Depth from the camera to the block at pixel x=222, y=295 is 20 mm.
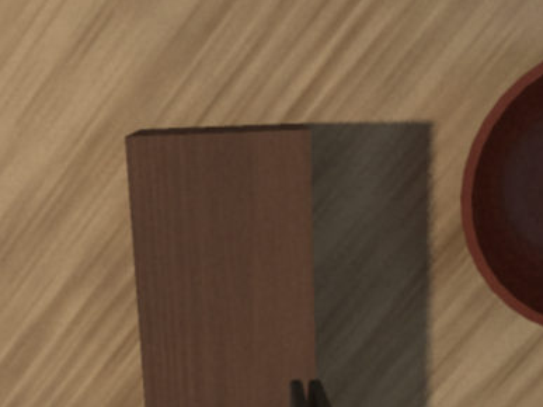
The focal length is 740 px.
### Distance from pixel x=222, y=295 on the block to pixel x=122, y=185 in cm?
5 cm

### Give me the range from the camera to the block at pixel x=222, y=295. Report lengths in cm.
20 mm can't be right. It looks like about 20 cm.

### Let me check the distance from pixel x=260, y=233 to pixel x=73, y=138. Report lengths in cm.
7 cm

